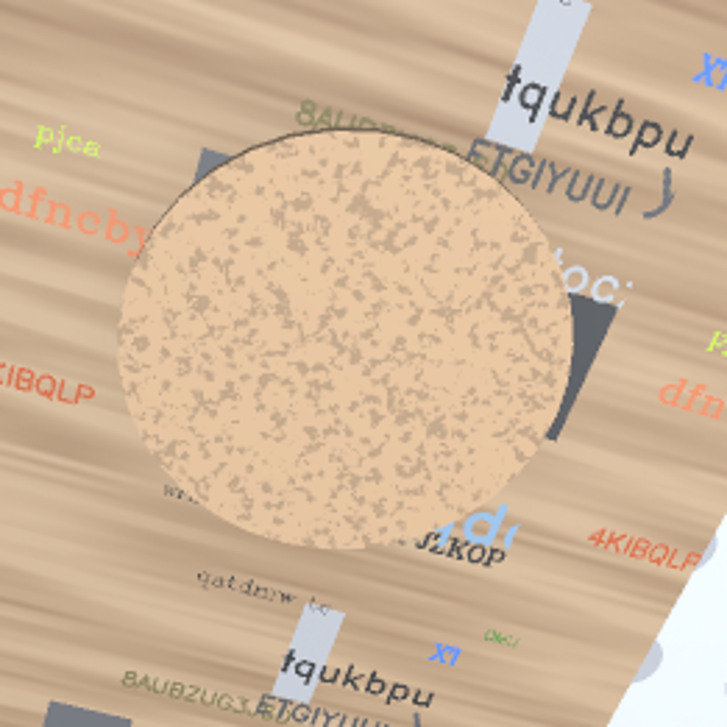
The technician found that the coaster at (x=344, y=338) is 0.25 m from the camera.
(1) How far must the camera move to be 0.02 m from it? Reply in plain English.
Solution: That would be 0.23 m.
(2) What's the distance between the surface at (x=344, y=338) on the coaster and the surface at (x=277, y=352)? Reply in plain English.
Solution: It comes to 0.015 m.
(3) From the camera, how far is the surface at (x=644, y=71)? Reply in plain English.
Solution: 0.234 m.
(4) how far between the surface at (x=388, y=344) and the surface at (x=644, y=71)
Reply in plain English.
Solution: 0.075 m
